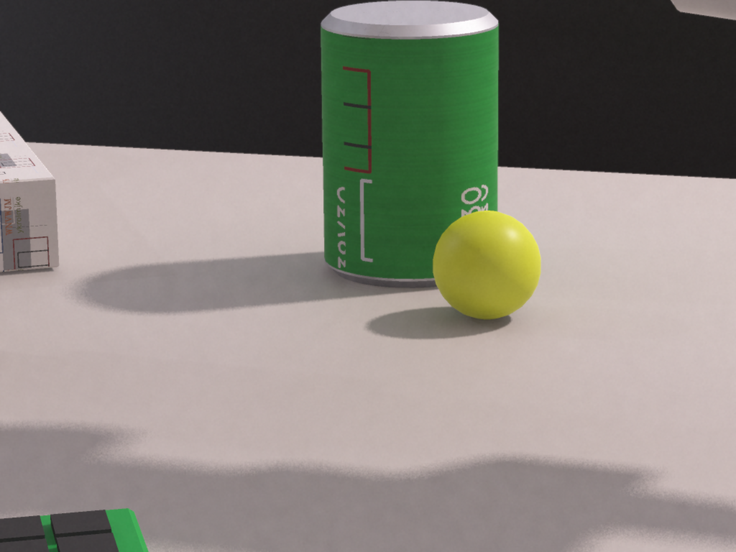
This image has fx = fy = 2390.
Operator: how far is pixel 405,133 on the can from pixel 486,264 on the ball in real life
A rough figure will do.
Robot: Approximately 8 cm.
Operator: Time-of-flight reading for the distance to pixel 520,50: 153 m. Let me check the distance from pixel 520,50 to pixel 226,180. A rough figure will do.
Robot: Close to 39 cm.
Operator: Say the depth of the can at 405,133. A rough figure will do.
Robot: It's 97 cm away.
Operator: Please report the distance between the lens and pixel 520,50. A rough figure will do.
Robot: It looks closer to 153 cm, so I'd double-check that 153 m.
